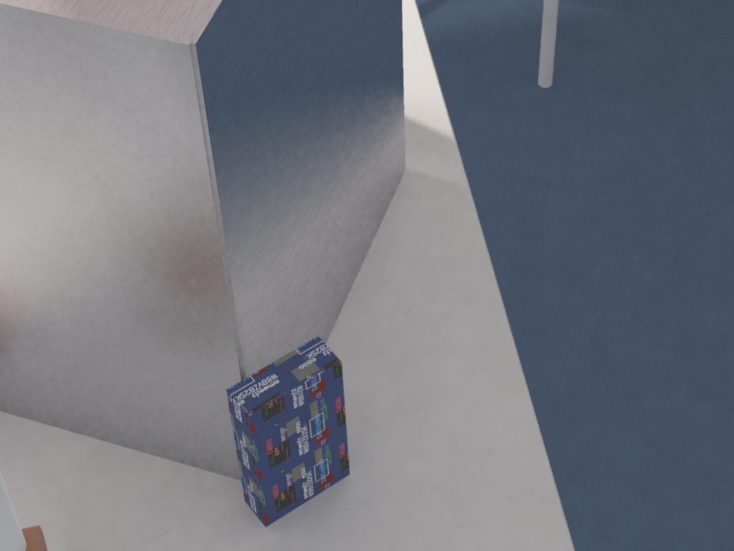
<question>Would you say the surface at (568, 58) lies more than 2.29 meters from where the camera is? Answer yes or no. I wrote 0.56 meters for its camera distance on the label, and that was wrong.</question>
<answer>yes</answer>
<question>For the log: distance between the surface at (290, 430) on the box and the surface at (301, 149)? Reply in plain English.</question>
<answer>From the surface at (290, 430) on the box to the surface at (301, 149) it is 0.25 meters.</answer>
